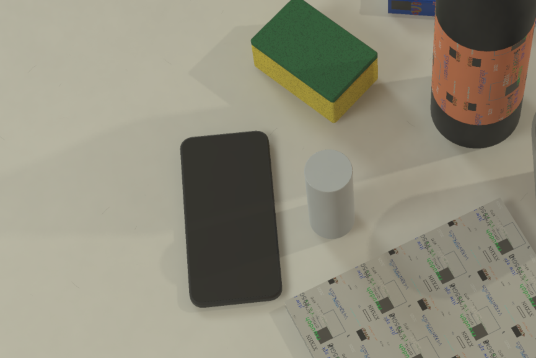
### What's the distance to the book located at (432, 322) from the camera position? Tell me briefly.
Close to 118.5 centimeters.

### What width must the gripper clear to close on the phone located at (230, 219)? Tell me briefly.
Around 7.3 centimeters across.

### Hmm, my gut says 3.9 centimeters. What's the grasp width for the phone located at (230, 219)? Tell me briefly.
Looks like 7.3 centimeters.

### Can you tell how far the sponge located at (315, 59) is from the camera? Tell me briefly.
Looks like 124.8 centimeters.

